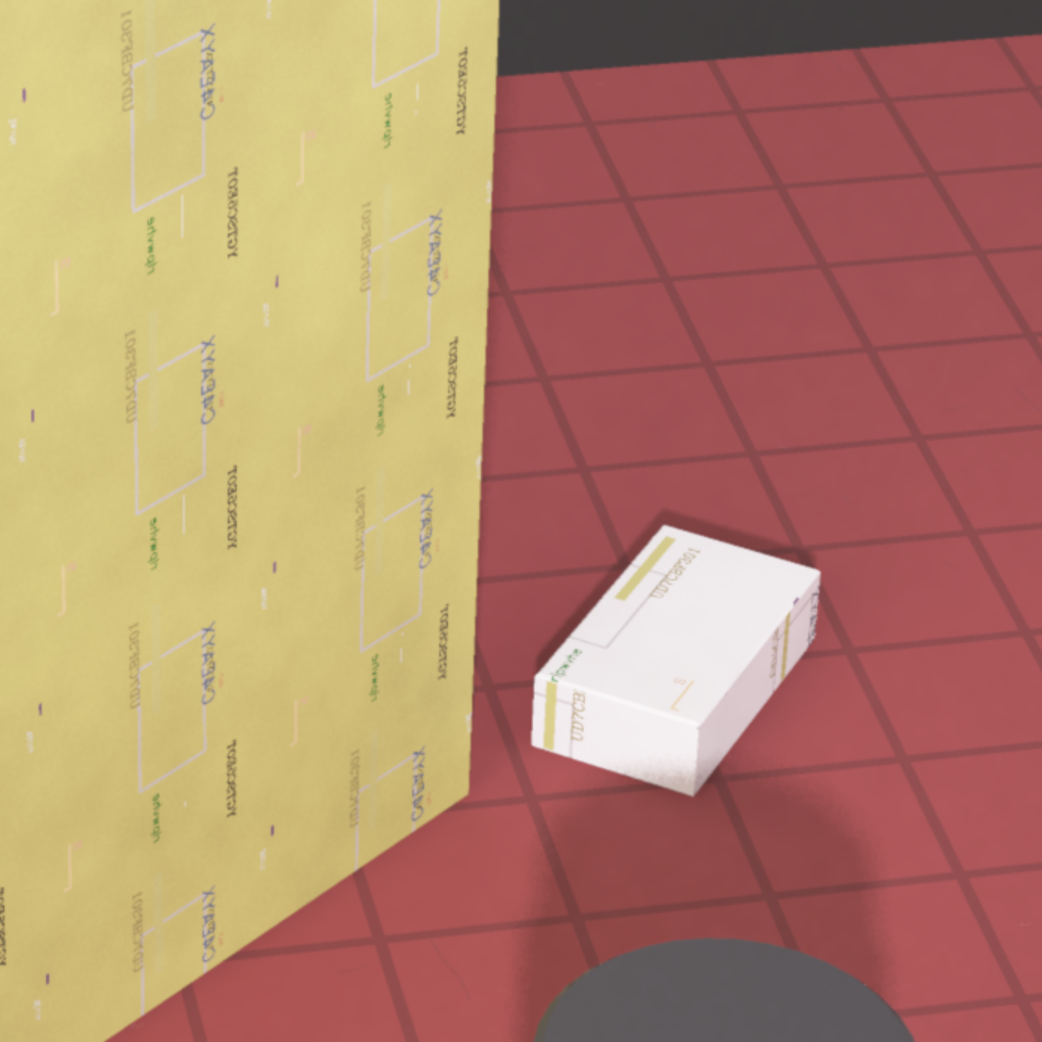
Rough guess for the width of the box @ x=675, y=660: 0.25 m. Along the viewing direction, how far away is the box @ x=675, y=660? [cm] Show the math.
Real size ~ 4.9 cm
Edge pixels: (599, 600), (752, 717)
Apparent size = sqrt((752 - 599)**2 + (717 - 600)**2) = 193 px
Focal length ~ 4610 px
Distance from the camera = focal length * real size / apparent size = 4610 * 4.9 / 193 = 117.0 cm
